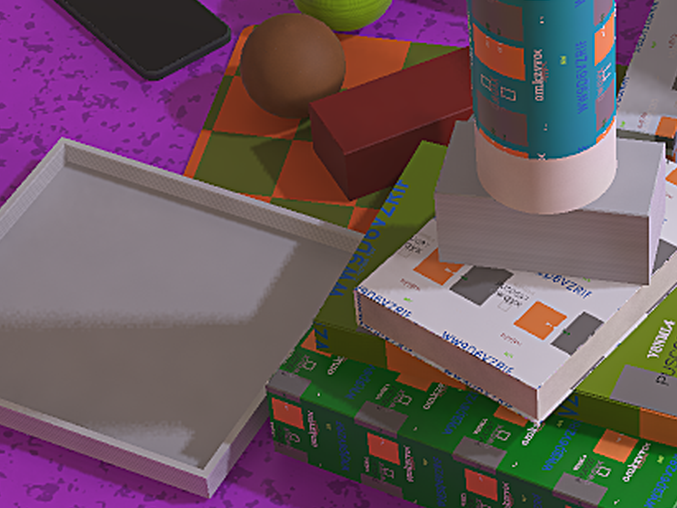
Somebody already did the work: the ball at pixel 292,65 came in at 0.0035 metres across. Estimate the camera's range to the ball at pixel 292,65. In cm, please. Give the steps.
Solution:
0.0035 metres can't be right, so I'll go by the picture.
True span: about 6.5 cm
Opposite edges: (251, 98), (330, 31)
Span in pixels = sqrt((330 - 251)^2 + (98 - 31)^2) = 104 px
Focal length: about 2830 px
Distance from the camera = focal length * true span / span in pixels = 2830 * 6.5 / 104 = 176.9 cm
